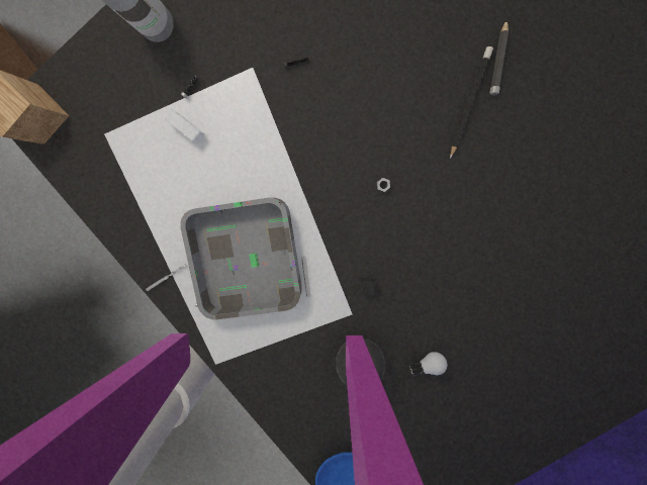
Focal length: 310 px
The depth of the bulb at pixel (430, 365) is 424 mm.
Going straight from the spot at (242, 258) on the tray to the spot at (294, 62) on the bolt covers 264 mm.
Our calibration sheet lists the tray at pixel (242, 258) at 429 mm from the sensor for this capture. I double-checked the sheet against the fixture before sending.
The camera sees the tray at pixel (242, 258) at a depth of 429 mm.
